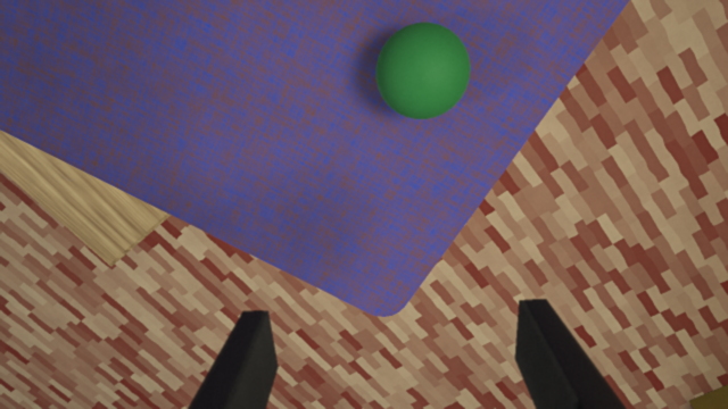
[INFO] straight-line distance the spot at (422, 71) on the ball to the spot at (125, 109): 16.8 cm
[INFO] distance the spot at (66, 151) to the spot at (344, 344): 90.3 cm
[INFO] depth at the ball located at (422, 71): 18 cm
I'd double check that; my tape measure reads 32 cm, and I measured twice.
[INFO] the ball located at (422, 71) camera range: 32 cm
